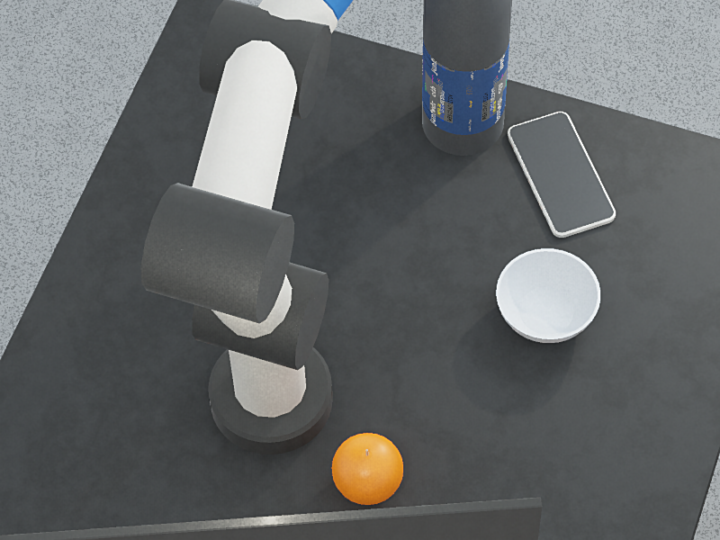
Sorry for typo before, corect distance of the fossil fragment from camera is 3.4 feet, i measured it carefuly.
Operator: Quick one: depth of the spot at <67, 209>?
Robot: 10.9 feet
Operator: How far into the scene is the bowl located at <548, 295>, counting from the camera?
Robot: 7.5 feet
